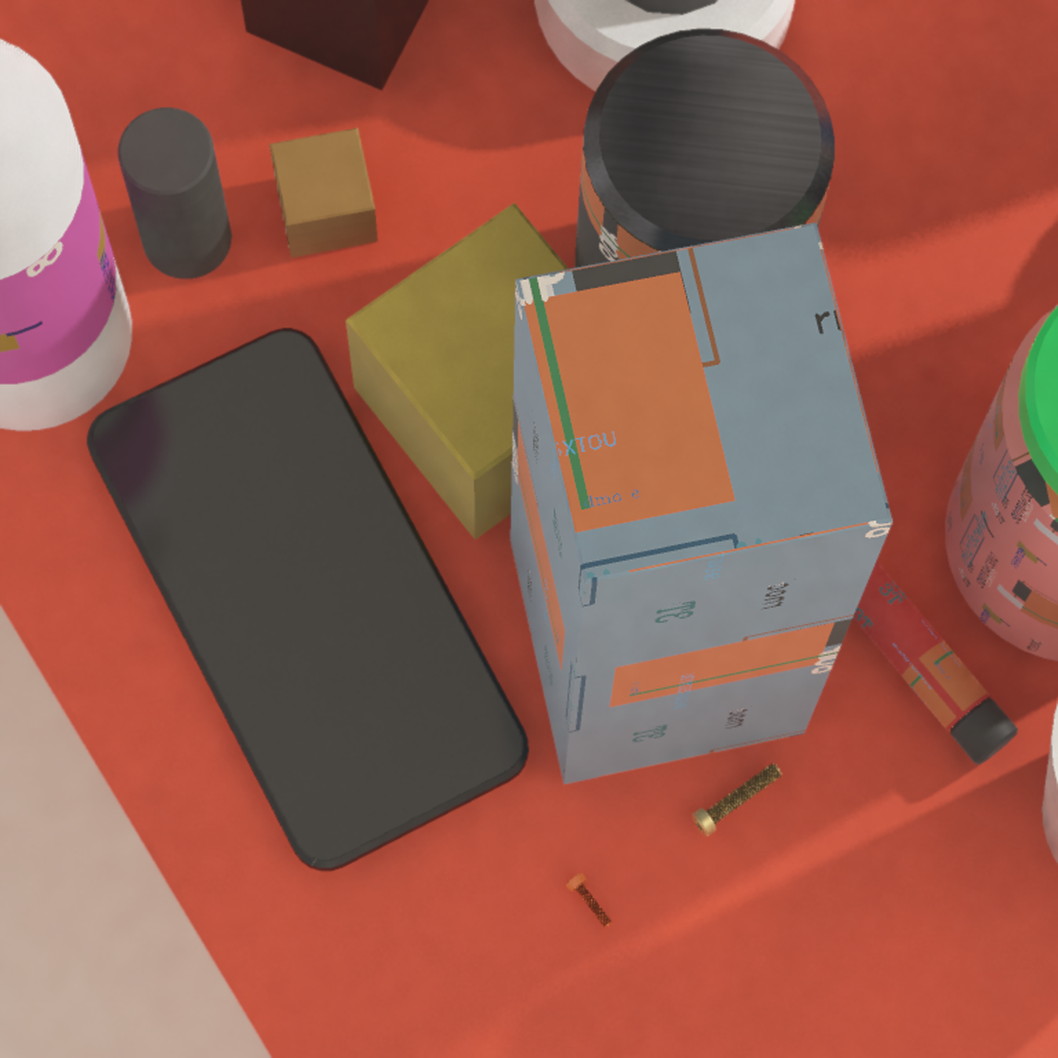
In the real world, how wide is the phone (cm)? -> about 7.2 cm
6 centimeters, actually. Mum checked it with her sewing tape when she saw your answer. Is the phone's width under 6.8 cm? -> yep
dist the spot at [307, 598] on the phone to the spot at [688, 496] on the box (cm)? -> about 18.7 cm
